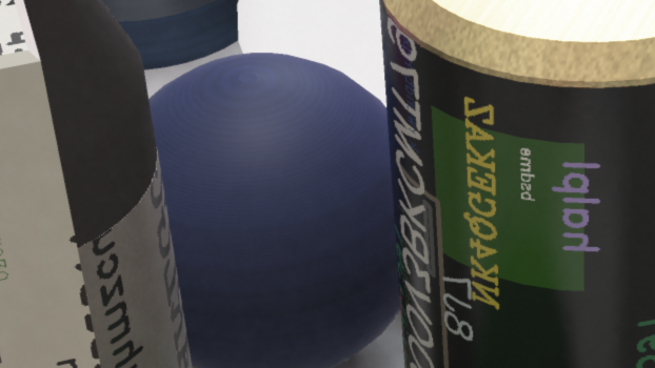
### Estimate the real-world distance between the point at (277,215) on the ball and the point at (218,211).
I'd say 1.1 cm.

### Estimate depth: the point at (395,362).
Around 39.9 cm.

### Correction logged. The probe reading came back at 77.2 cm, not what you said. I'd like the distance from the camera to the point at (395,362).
It's 77.2 cm away.

